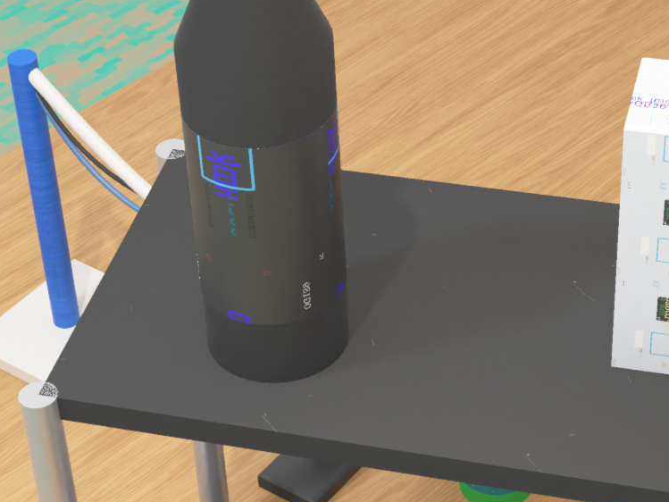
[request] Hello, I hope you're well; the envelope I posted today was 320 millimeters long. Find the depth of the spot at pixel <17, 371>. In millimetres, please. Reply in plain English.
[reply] About 1553 millimeters from the camera.
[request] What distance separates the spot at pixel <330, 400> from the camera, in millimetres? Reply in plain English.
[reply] I'd estimate 1036 millimeters.
